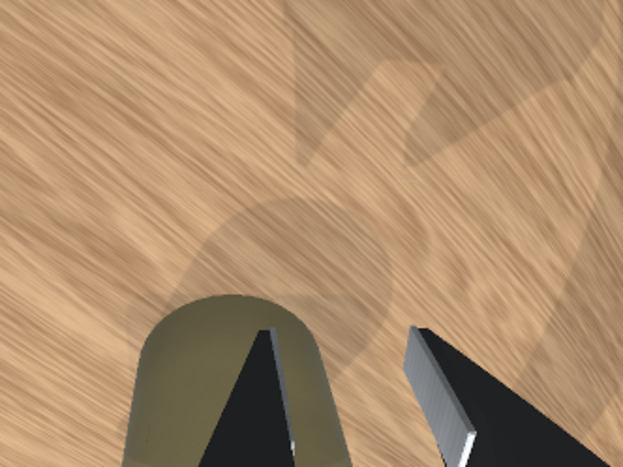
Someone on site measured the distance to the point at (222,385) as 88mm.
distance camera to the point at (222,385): 88mm
